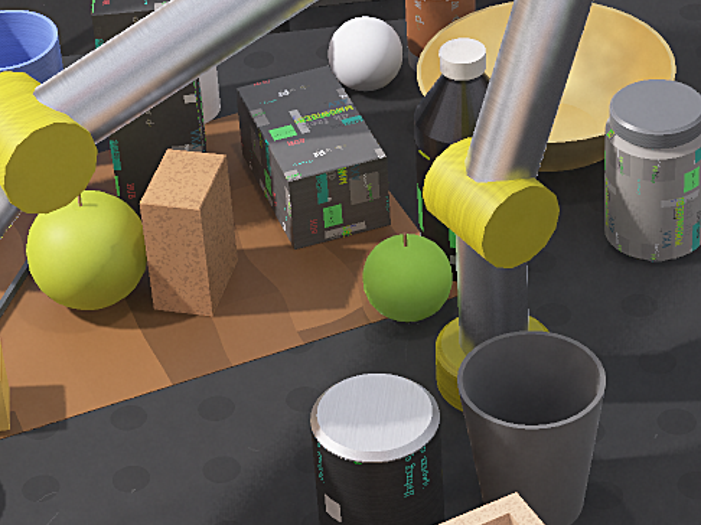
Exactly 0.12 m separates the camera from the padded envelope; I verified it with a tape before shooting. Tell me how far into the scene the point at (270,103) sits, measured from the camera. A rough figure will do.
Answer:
1.7 m
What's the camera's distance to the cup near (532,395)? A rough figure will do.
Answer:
1.4 m
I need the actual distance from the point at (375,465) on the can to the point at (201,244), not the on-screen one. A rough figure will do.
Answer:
0.3 m
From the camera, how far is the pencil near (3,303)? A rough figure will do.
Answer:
1.6 m
